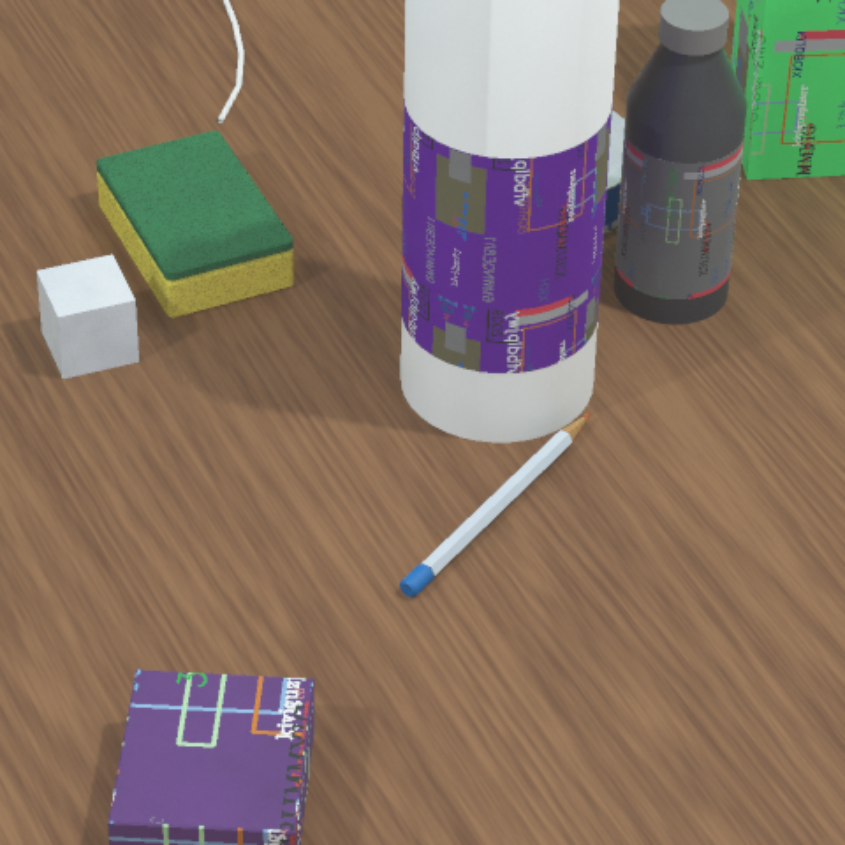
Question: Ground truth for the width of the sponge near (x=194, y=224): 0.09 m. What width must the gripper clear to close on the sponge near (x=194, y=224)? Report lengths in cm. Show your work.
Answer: True span ≈ 9.0 cm (as stated)
So the width is 9.0 cm.
